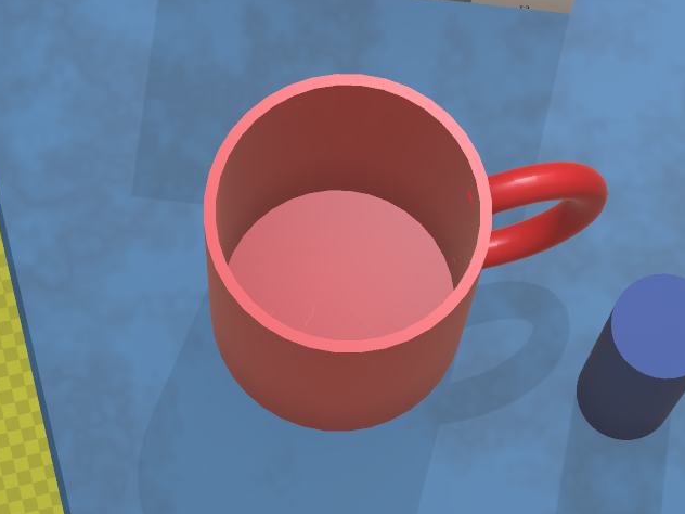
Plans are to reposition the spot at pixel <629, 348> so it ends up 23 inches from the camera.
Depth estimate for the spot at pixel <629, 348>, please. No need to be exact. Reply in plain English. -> The camera sees the spot at pixel <629, 348> at a depth of 28 inches.
